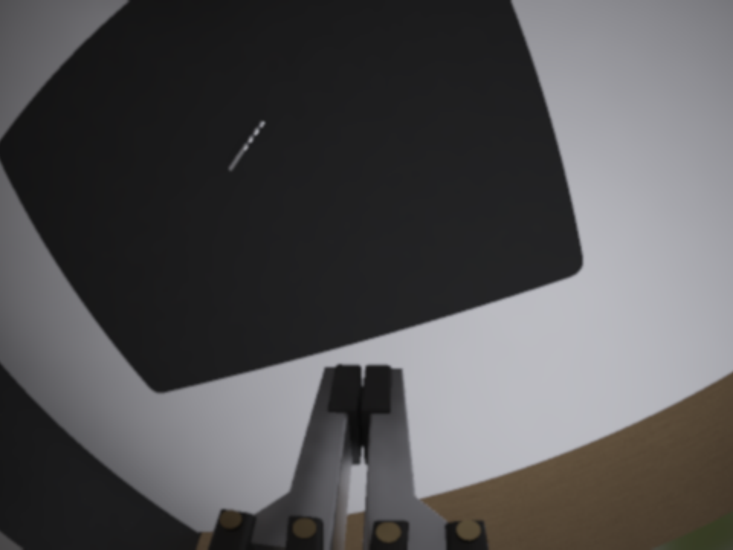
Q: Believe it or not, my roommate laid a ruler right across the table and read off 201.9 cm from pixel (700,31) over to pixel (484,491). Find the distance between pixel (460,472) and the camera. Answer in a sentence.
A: The distance from the camera to pixel (460,472) is 47.1 cm.
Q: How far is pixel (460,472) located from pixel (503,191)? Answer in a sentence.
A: The vector from pixel (460,472) to pixel (503,191) has a length of 36.1 cm.
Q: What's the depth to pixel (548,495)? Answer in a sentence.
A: Measured from the camera, pixel (548,495) is 176.6 cm away.
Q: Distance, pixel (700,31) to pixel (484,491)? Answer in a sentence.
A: Measured point to point, pixel (700,31) and pixel (484,491) are 201.9 cm apart.
